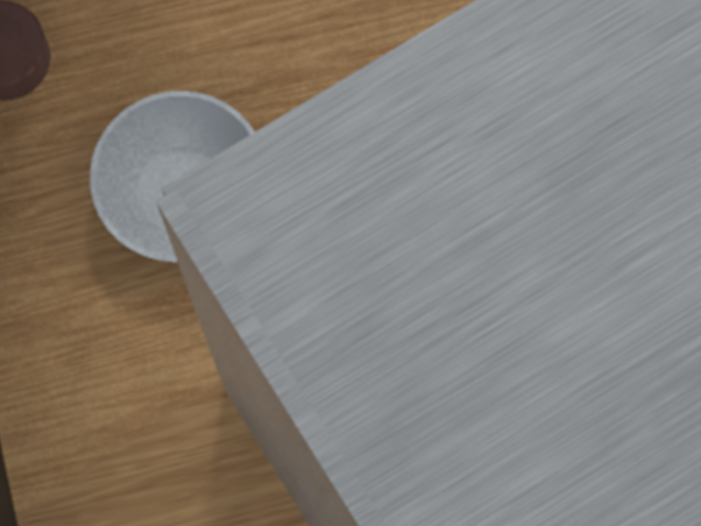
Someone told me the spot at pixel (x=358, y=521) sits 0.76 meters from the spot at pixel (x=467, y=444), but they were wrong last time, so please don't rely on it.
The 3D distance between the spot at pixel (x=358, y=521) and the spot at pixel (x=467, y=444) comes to 0.06 meters.
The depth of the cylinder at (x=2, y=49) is 1.7 meters.
